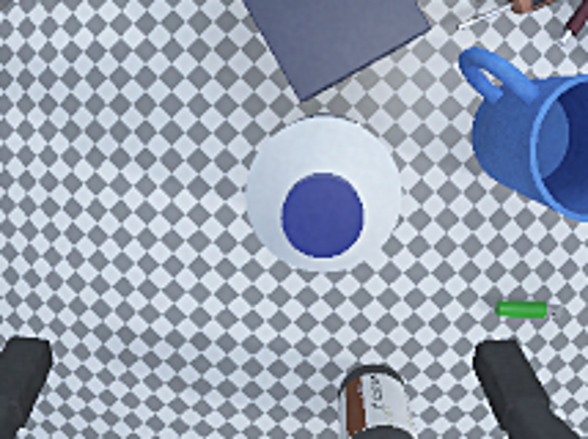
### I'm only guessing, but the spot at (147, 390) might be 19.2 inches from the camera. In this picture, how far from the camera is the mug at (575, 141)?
13.5 inches.

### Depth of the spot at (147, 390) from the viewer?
16.1 inches.

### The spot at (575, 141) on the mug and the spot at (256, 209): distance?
8.4 inches.

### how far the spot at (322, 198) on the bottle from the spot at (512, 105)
5.4 inches.

